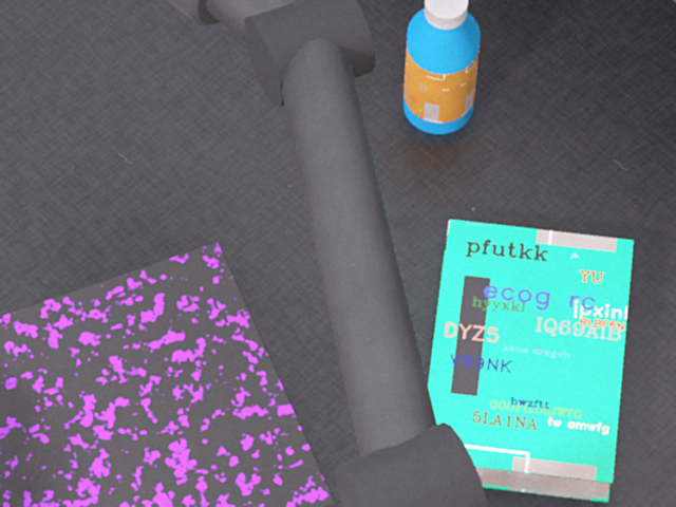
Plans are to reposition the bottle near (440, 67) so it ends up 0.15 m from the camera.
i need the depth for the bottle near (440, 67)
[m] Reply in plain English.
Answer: It's roughly 2.04 m from the lens.
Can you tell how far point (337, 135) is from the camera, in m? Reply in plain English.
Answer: Roughly 1.74 m from the viewpoint.
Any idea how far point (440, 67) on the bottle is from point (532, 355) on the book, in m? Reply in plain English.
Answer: 0.22 m
